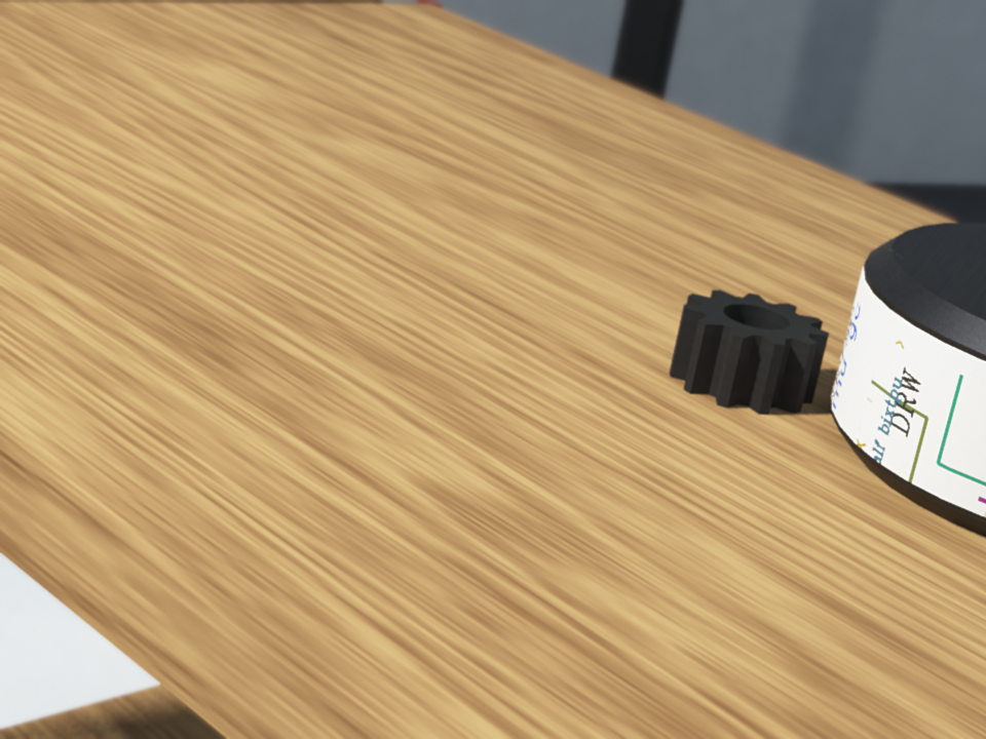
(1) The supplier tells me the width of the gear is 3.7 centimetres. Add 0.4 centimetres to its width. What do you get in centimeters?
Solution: 4.1 centimetres.
